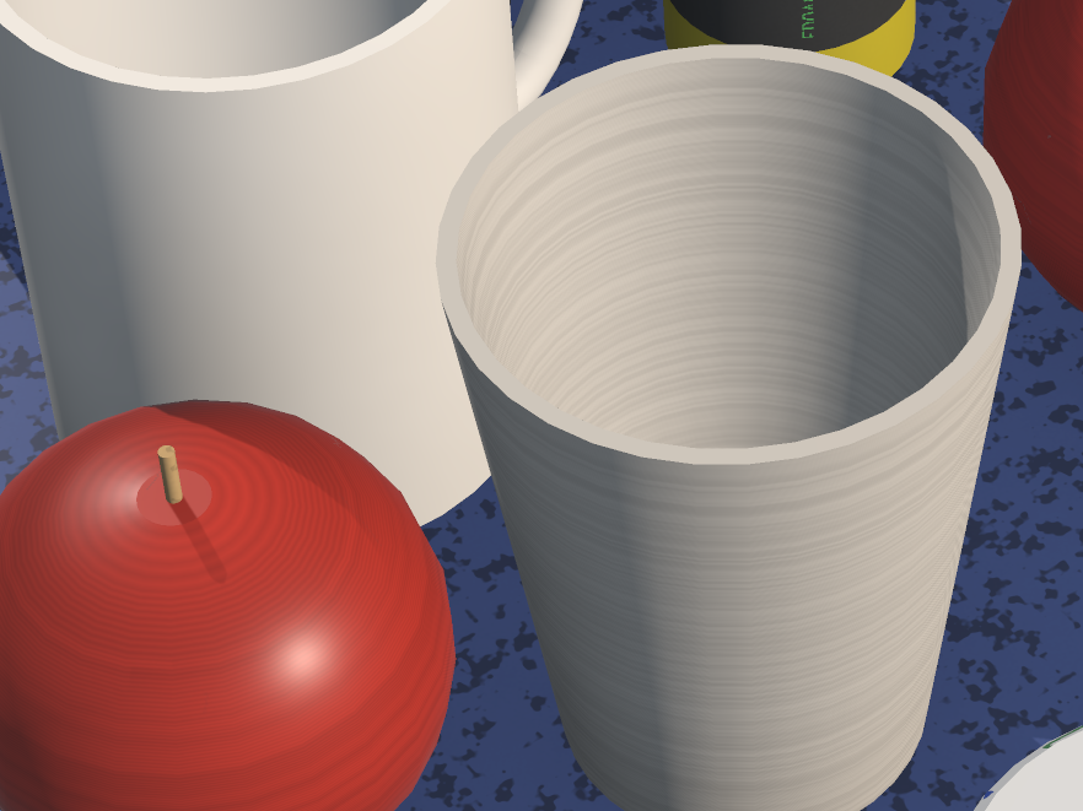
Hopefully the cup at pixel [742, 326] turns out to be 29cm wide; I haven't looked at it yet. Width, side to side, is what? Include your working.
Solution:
Distance from the camera ≈ 66.6 cm
Edge pixels: (466, 385), (973, 492)
Span in pixels = sqrt((973 - 466)^2 + (492 - 385)^2) = 518 px
Focal length ≈ 4560 px
Actual span = distance from the camera * span in pixels / focal length = 66.6 * 518 / 4560 = 7.6 cm
